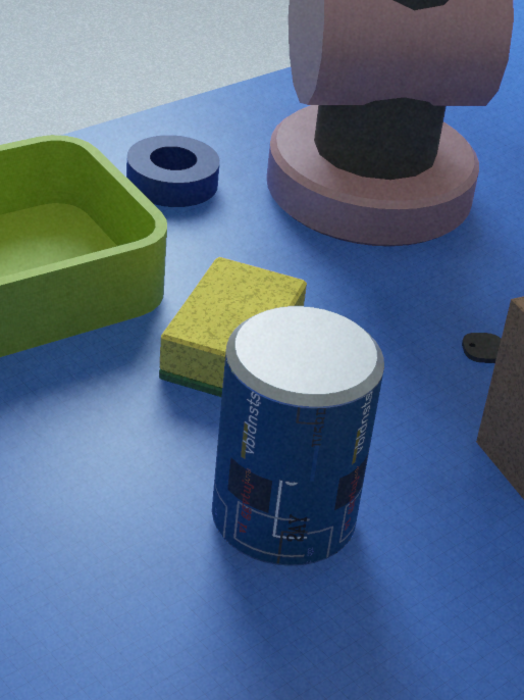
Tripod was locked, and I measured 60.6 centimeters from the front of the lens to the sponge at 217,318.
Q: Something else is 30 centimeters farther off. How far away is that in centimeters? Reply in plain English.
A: It works out to 90.6 centimeters.
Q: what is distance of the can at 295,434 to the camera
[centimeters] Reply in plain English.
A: The depth is 48.4 centimeters.
